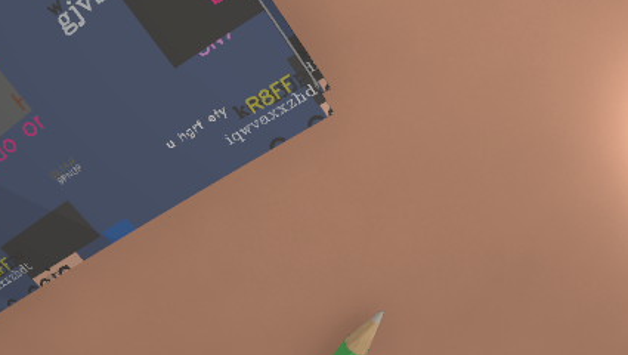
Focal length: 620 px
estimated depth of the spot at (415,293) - 6 in
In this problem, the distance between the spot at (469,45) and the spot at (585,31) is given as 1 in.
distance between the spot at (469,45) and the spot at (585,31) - 1 in
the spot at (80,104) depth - 4 in
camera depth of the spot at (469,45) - 5 in
